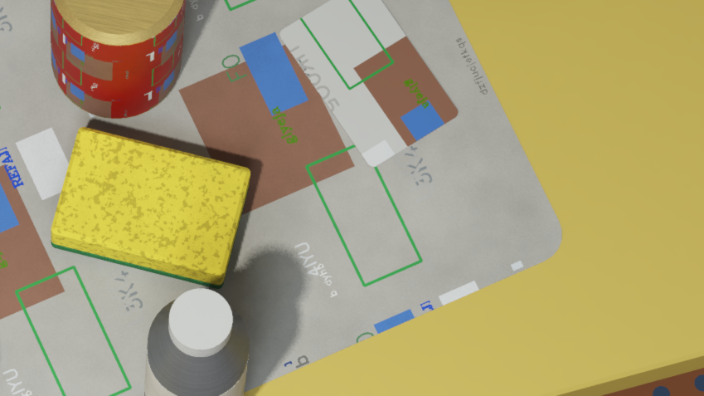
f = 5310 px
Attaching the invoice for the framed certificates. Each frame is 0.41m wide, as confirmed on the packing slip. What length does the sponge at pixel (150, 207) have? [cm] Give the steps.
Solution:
Distance: about 263.2 cm
Endpoints: (63, 185), (237, 229)
Apparent size = sqrt((237 - 63)^2 + (229 - 185)^2) = 179 px
Real size = distance * apparent size / focal length = 263.2 * 179 / 5310 = 8.9 cm
